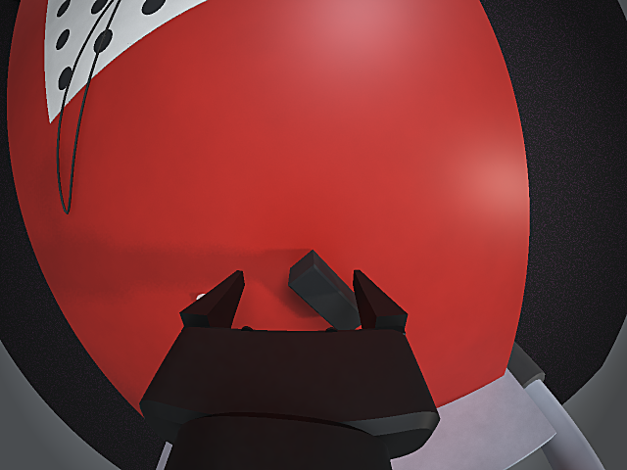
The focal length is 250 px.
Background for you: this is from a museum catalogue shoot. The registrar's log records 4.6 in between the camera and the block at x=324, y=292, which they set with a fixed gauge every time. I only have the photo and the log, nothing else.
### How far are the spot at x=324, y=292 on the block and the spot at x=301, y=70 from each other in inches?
4.3 in

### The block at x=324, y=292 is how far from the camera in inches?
4.6 in

